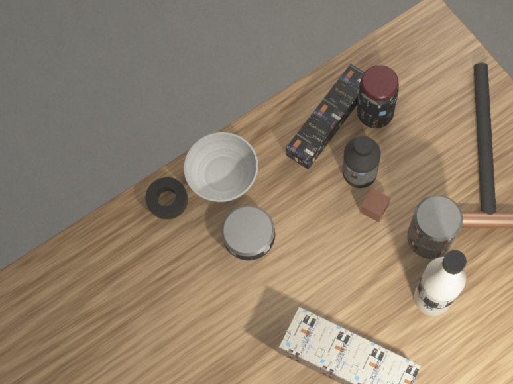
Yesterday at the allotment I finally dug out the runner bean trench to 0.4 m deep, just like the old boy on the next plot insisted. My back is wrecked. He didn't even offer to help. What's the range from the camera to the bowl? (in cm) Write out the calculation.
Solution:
Actual size: about 11.9 cm
Edge pixels: (184, 167), (257, 167)
Size in the image = 257 - 184 = 73 px
Focal length: about 840 px
Distance = focal length * actual size / size in the image = 840 * 11.9 / 73 = 136.9 cm
